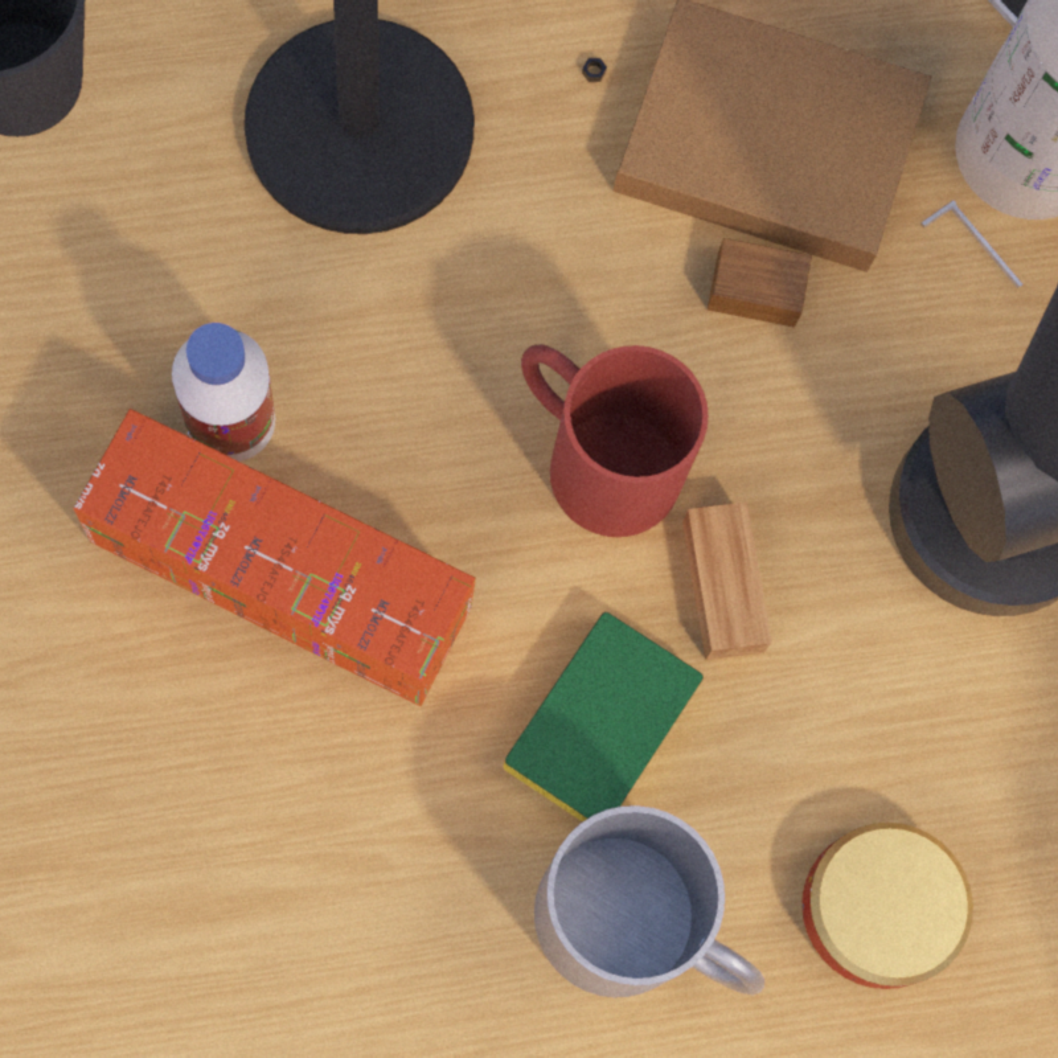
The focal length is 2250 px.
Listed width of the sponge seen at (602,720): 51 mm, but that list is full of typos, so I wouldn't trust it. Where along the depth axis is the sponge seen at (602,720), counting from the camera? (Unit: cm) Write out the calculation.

Physical size ≈ 6.5 cm
Edge pixels: (552, 688), (654, 755)
Size in the image = √((654 − 552)² + (755 − 688)²) = 122 px
Depth = focal length × physical size / size in the image = 2250 × 6.5 / 122 = 119.9 cm
